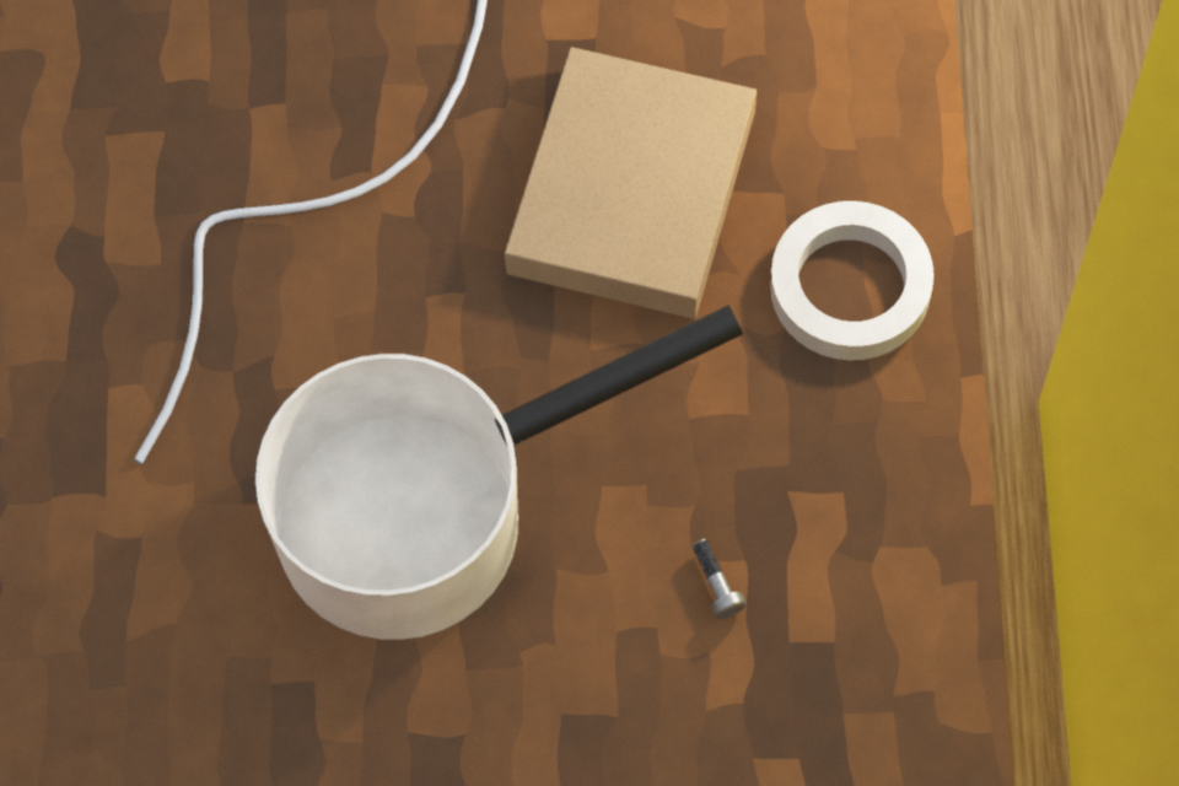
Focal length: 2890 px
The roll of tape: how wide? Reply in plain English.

Approximately 0.11 m.

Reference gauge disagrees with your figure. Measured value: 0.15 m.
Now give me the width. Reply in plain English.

0.15 m wide.

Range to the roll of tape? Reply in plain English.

2.77 m.

